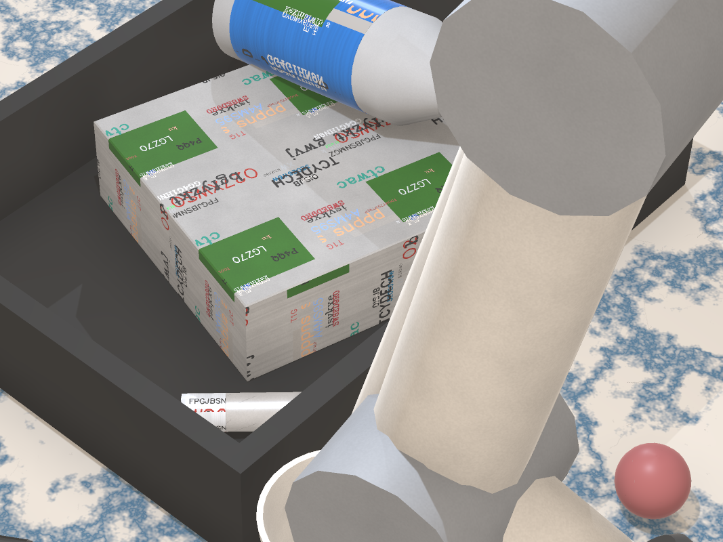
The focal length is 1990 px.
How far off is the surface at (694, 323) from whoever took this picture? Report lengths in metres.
about 1.152 m
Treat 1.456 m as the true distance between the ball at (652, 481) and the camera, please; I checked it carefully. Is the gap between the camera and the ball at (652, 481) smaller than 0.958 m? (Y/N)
N
